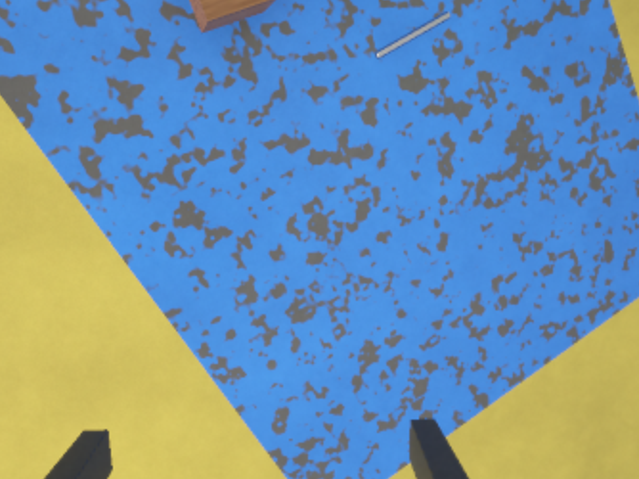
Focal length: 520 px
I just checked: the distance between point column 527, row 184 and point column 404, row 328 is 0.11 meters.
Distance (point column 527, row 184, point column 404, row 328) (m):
0.11
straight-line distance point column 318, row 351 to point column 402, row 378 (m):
0.06
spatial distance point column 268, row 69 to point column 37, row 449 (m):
0.22
